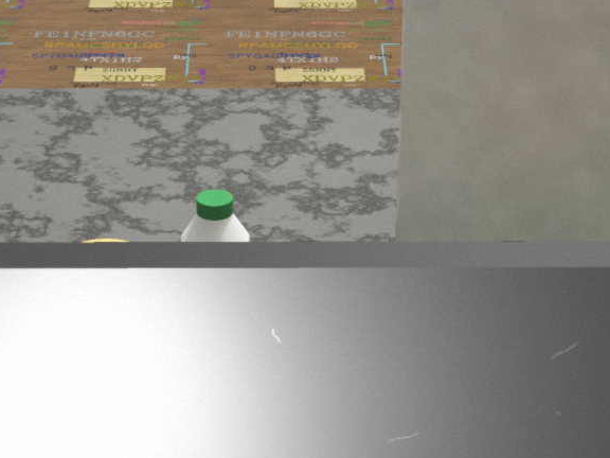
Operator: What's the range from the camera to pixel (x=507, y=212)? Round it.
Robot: around 158 centimetres
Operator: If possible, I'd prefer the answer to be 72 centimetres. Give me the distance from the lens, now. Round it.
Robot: around 158 centimetres
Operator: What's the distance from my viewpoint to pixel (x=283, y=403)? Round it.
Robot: around 75 centimetres
